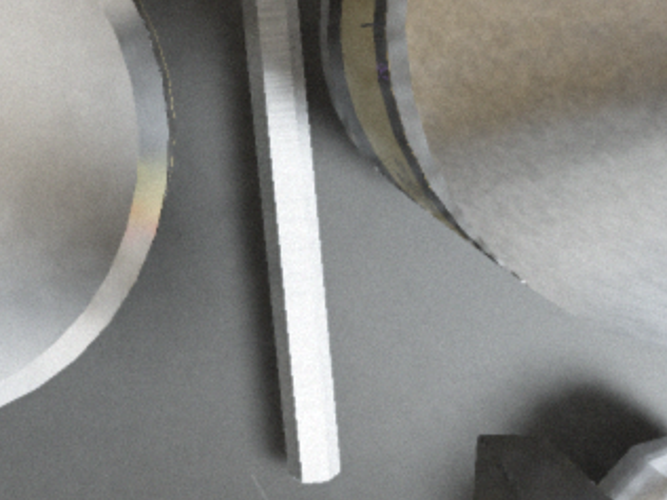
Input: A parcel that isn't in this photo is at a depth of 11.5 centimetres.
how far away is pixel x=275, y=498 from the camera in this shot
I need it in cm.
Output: 22
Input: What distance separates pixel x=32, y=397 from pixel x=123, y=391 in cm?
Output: 1.6
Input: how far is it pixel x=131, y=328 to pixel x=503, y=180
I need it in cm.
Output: 11.1
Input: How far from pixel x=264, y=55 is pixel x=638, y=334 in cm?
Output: 9.5
